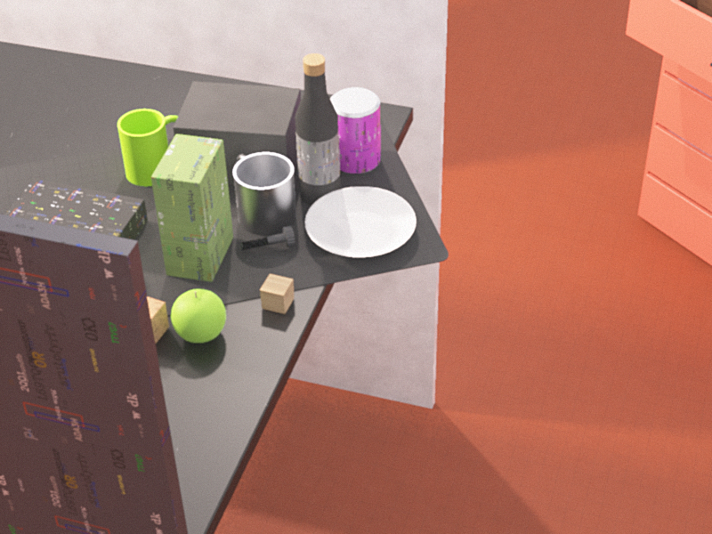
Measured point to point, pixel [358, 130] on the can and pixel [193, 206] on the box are 0.32m apart.
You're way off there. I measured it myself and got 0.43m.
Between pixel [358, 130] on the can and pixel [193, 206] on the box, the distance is 0.43m.
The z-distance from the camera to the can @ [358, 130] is 2.53m.
